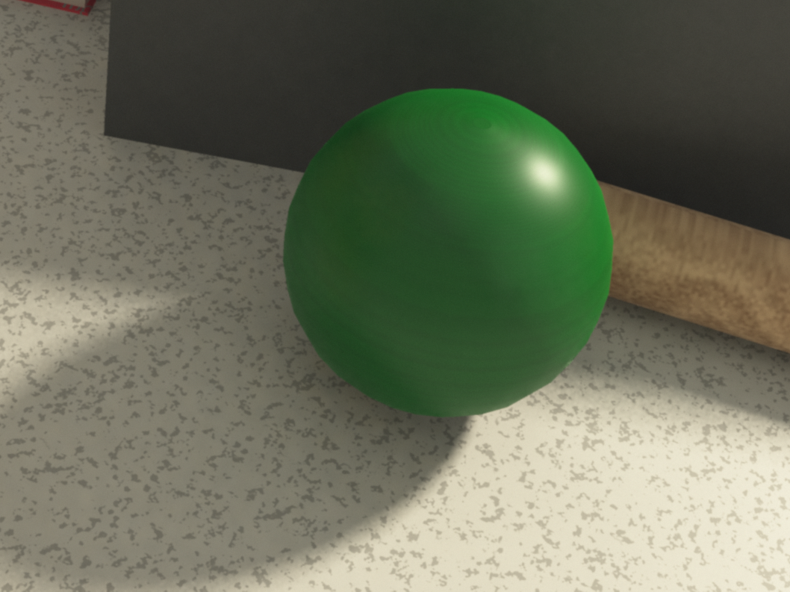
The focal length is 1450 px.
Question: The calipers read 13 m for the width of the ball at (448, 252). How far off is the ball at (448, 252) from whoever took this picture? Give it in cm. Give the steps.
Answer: 13 m can't be right, so I'll go by the picture.
Real span ≈ 6.4 cm
Edge pixels: (305, 331), (591, 172)
Apparent span = √((591 − 305)² + (331 − 172)²) = 327 px
Depth = focal length × real span / apparent span = 1450 × 6.4 / 327 = 28.4 cm
